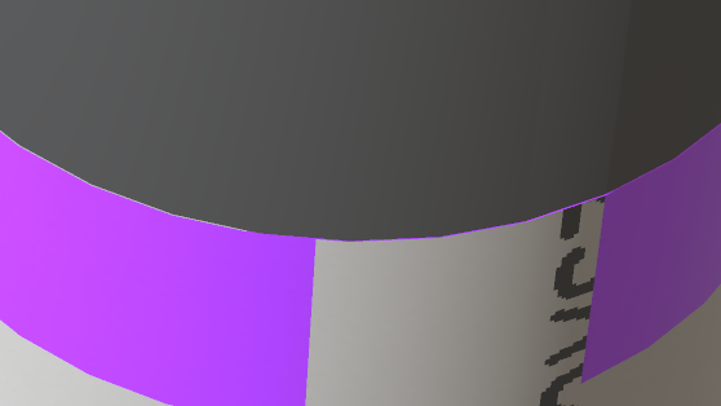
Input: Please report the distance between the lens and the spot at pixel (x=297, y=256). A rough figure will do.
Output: Its depth is about 35 cm.
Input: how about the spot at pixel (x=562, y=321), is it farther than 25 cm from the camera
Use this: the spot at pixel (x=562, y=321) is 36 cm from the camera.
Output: Yes
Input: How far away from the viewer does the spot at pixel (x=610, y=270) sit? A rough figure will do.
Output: 36 cm from the camera.
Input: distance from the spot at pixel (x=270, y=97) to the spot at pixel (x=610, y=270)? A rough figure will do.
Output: Straight line: 4 cm.
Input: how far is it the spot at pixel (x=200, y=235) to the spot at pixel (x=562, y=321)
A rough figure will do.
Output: Straight line: 3 cm.
